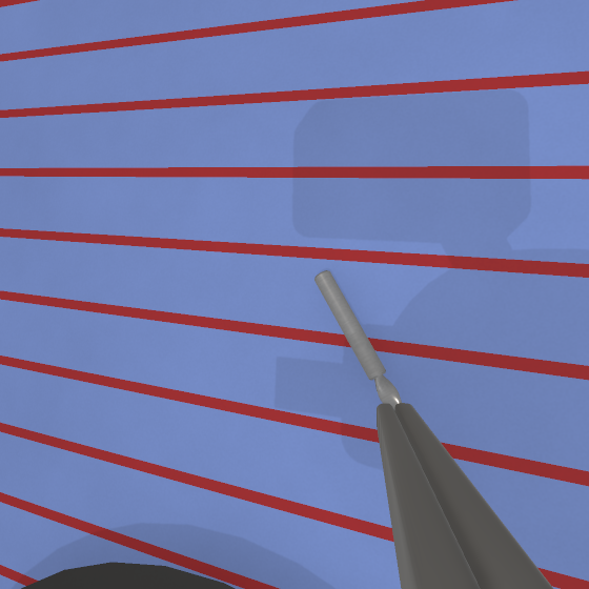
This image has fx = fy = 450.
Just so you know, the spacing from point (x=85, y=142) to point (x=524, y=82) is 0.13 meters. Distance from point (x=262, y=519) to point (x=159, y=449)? 0.04 meters
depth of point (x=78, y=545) 0.14 meters
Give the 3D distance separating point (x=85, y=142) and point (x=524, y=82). 0.13 meters
